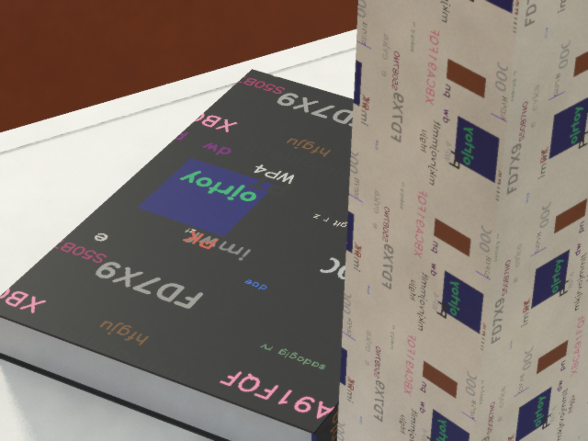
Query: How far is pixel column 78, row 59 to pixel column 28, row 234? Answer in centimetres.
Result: 74.5 cm
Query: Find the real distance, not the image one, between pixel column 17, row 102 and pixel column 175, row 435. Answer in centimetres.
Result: 84.5 cm
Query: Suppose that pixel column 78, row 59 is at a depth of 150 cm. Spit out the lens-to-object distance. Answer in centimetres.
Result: 150 cm
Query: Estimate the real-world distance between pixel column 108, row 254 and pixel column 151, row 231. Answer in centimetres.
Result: 2.2 cm
